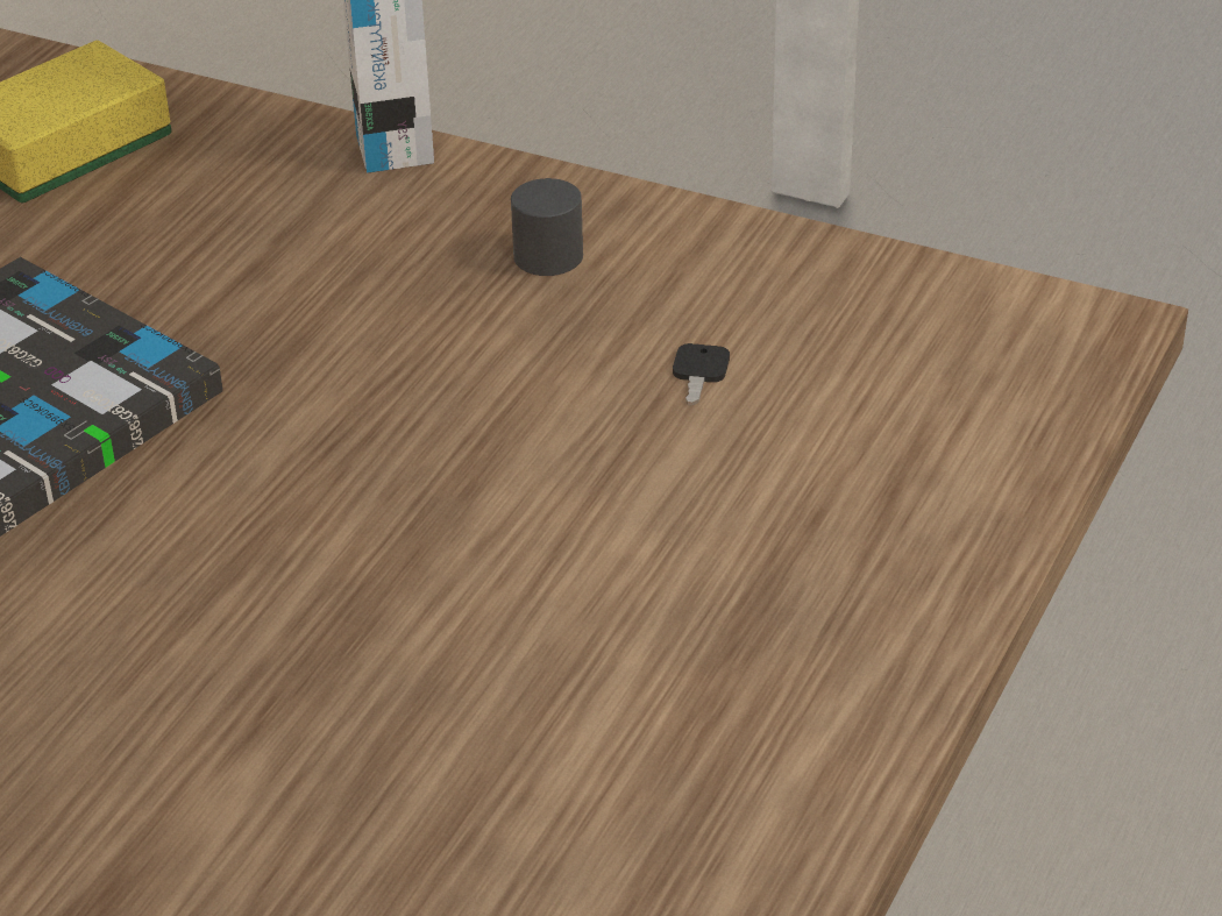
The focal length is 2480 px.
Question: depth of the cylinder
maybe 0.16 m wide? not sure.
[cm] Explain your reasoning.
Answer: Real span ~ 3.8 cm
Edges: (513, 228), (581, 225)
Span in pixels = sqrt((581 - 513)**2 + (228 - 225)**2) = 68 px
Depth = focal length * real span / span in pixels = 2480 * 3.8 / 68 = 138.6 cm
